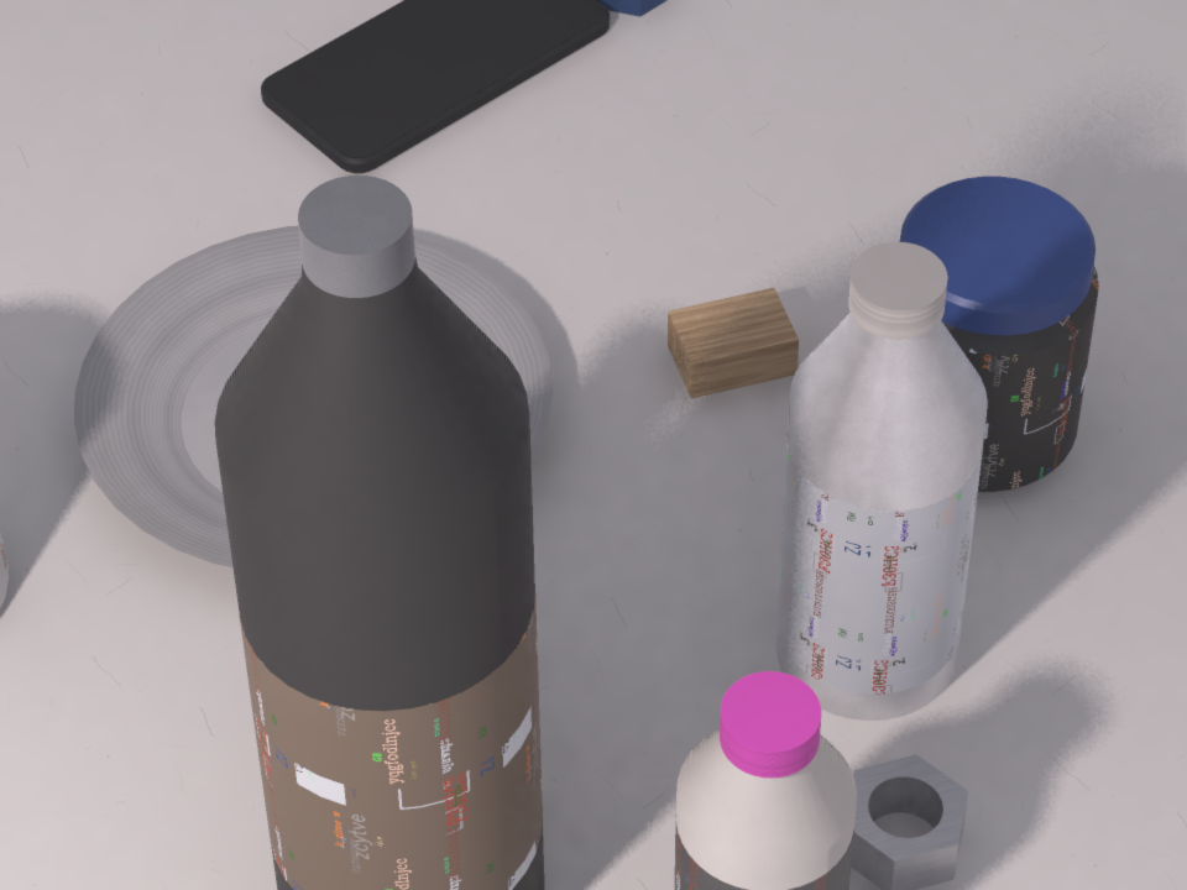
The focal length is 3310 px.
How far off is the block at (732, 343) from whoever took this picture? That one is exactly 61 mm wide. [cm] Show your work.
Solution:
Actual size ≈ 6.1 cm (given)
Opposite edges: (673, 356), (793, 328)
Size in the image = √((793 - 673)² + (356 - 328)²) = 123 px
Depth = focal length × actual size / size in the image = 3310 × 6.1 / 123 = 164.2 cm
